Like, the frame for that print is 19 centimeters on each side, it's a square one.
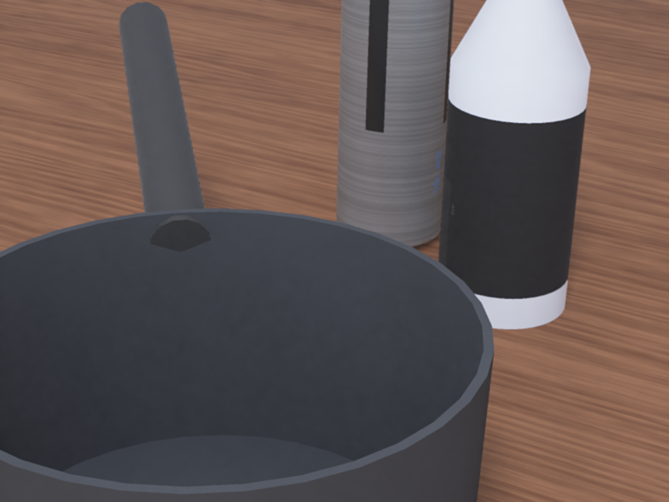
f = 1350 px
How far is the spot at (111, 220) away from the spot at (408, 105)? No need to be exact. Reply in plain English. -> My estimate is 21 centimeters.
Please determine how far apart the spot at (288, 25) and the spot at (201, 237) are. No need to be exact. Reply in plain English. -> 58 centimeters or so.
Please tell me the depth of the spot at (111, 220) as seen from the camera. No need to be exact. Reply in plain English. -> It's about 46 centimeters away.
